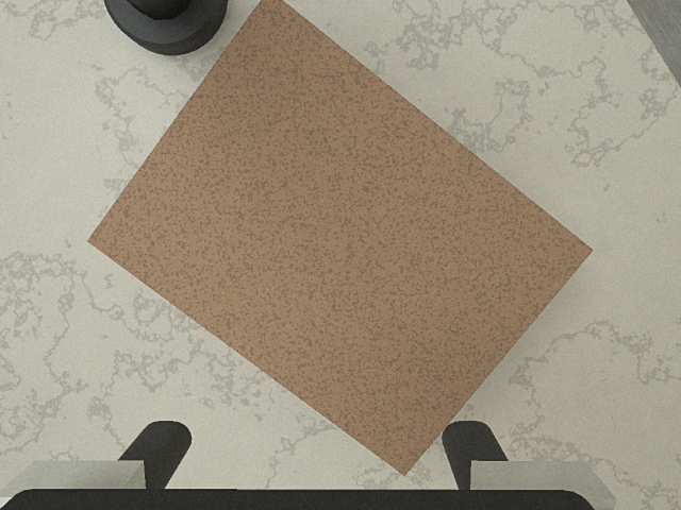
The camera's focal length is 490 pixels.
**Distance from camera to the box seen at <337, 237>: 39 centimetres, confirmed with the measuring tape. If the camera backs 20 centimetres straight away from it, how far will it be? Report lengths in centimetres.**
59 centimetres

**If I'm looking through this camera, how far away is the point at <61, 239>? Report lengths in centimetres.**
51 centimetres

